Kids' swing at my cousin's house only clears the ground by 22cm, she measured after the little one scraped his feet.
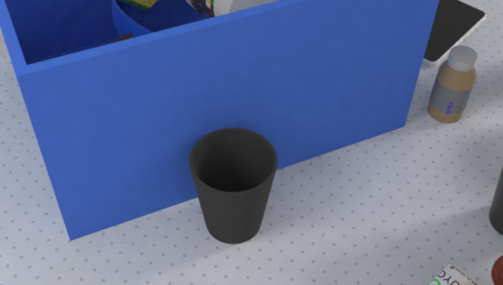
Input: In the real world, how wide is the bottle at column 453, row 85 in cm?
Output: 4.2cm
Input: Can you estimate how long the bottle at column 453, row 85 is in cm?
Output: 9.5cm
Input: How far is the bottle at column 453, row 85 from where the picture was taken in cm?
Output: 73.5cm
